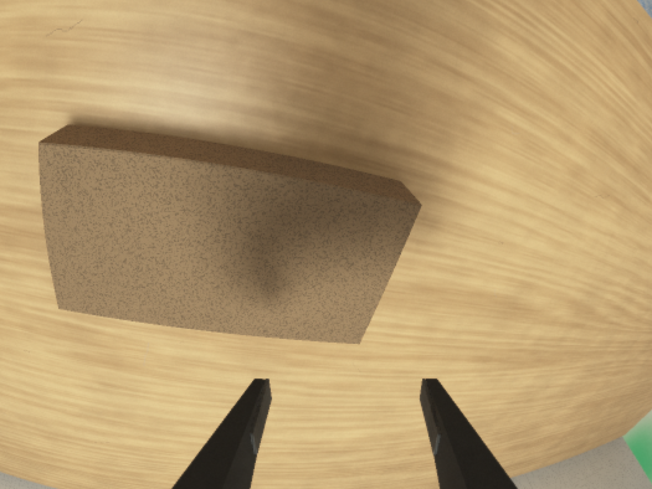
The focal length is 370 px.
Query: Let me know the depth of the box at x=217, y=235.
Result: Roughly 0.166m from the viewpoint.
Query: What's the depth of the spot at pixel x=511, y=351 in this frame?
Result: 0.322m or so.
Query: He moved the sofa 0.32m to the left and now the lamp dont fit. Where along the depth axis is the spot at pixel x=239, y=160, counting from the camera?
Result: The camera is 0.159m from the spot at pixel x=239, y=160.
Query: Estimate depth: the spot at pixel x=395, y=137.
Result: Around 0.189m.
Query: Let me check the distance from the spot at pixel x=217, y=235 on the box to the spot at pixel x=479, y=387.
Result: Close to 0.323m.
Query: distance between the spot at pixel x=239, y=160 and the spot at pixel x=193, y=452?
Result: Somewhere around 0.322m.
